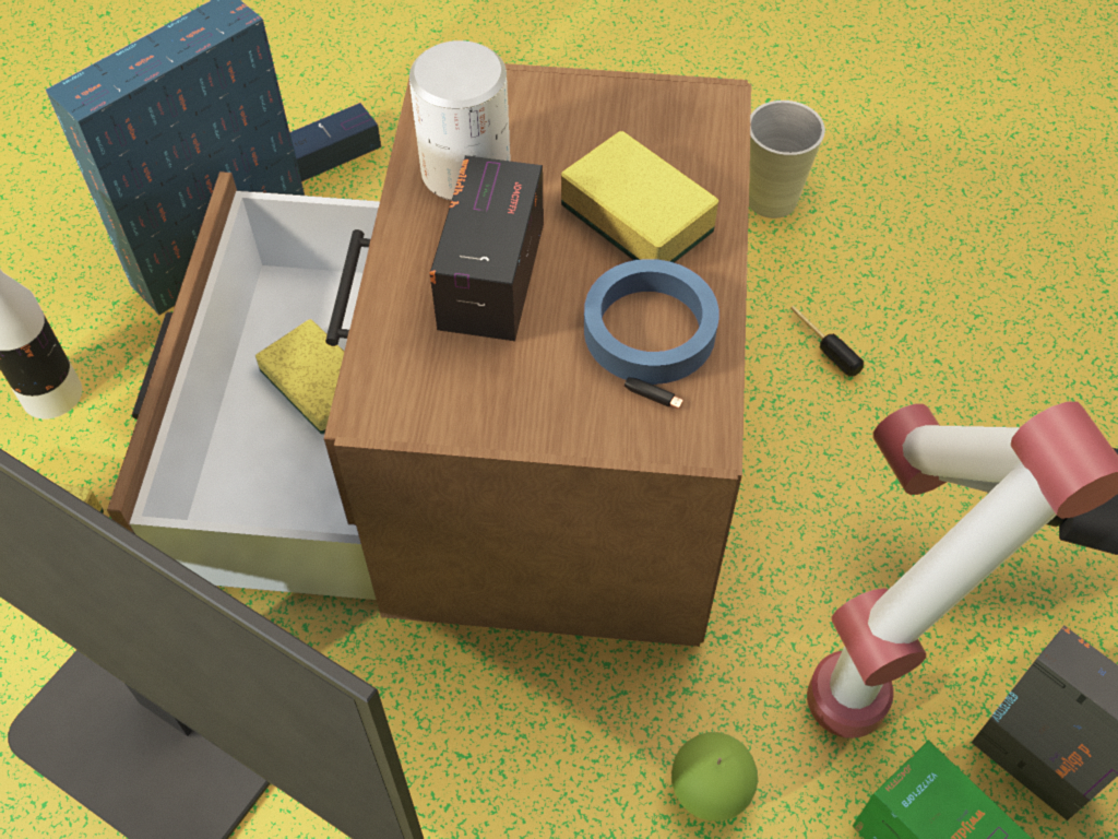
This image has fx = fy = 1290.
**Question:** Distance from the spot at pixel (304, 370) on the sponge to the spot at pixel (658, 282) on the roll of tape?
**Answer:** 17.2 in.

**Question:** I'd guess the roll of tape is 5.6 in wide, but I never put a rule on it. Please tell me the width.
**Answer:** 3.9 in.

